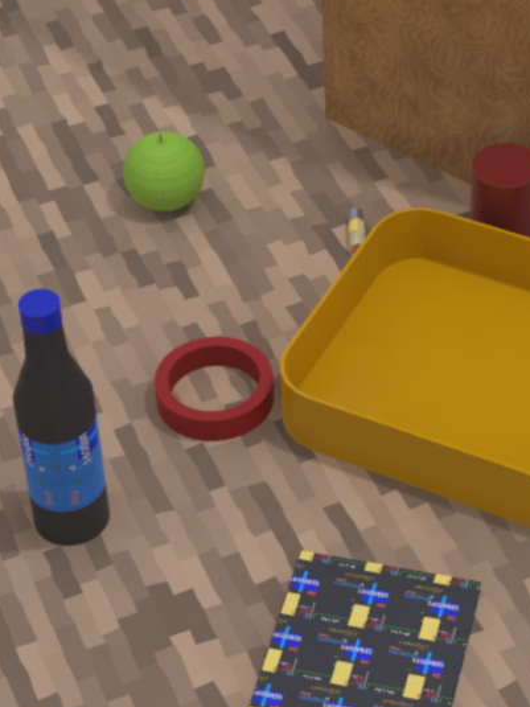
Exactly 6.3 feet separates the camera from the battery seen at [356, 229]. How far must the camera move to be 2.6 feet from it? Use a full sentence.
Going by the figure you gave, it's 3.7 feet.
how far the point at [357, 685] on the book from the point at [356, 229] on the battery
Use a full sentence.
Going straight from the point at [357, 685] on the book to the point at [356, 229] on the battery covers 1.6 feet.
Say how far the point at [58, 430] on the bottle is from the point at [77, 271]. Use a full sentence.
Measured in 3D, the distance from the point at [58, 430] on the bottle to the point at [77, 271] is 1.1 feet.
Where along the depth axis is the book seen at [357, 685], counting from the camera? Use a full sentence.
The book seen at [357, 685] has a depth from the camera of 5.1 feet.
